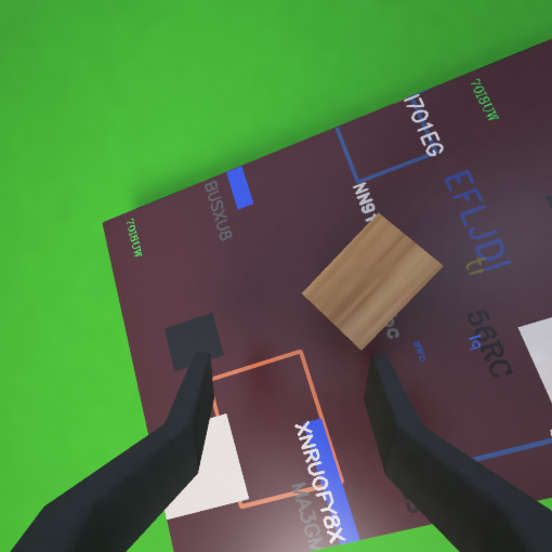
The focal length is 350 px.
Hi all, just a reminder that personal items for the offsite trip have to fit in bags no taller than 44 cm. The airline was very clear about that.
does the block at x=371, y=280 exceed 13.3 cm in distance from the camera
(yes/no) no
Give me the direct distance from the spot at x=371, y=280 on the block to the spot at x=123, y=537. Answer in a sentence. I'd say 9.2 cm.
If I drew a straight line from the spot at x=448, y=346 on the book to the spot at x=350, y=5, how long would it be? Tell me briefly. Roughly 18.4 cm in a straight line.
